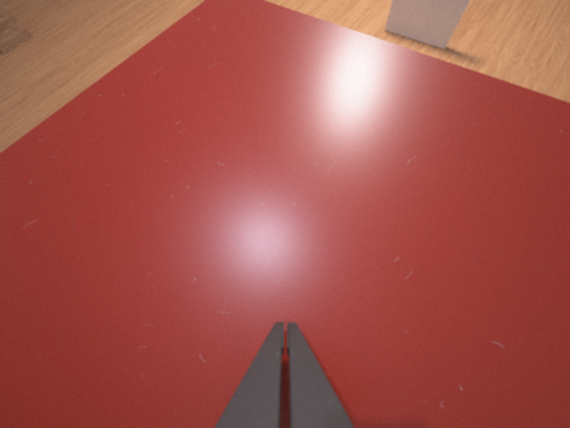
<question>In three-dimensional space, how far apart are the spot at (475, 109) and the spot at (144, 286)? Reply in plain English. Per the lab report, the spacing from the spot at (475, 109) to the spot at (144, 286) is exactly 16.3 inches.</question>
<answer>From what you told me, 16.3 inches.</answer>
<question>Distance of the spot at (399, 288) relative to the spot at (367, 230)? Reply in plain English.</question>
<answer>2.3 inches</answer>
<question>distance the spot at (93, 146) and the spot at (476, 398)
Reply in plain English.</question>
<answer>18.6 inches</answer>
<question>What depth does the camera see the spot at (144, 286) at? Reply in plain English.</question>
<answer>That's 9.1 inches.</answer>
